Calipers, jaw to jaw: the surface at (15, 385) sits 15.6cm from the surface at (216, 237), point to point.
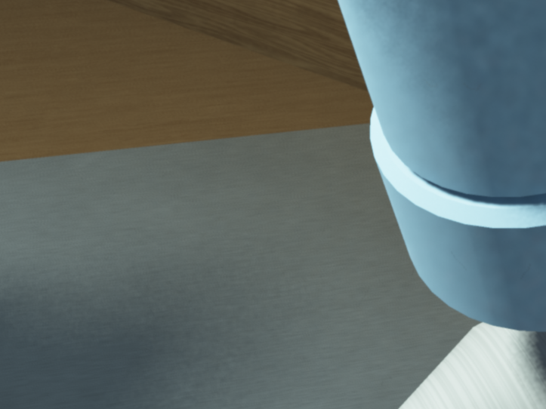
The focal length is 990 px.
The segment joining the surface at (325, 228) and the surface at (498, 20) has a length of 47.3cm.
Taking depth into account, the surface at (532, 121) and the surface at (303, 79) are 212.3cm apart.
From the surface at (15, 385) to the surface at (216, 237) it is 15.6cm.
